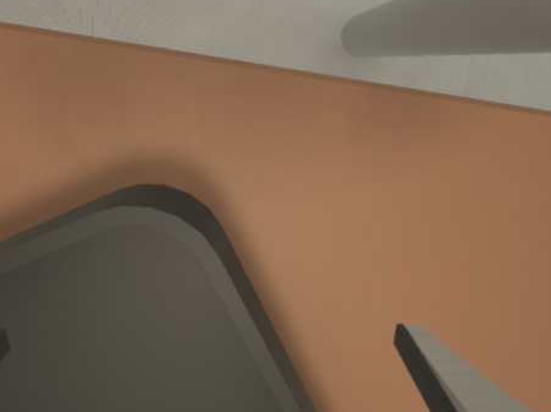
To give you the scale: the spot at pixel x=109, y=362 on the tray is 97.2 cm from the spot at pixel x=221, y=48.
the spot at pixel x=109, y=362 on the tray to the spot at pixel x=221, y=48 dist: 97.2 cm
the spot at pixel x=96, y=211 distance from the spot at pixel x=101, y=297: 6.7 cm
